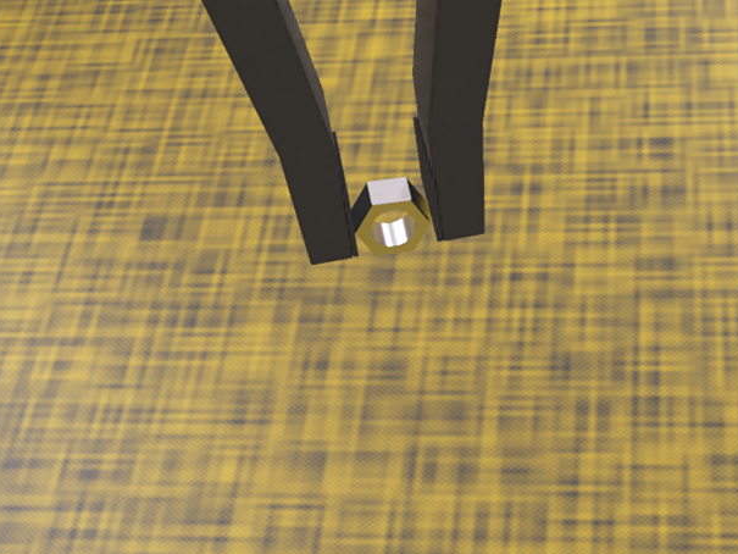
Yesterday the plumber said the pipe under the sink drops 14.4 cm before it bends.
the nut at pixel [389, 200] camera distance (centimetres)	38.5
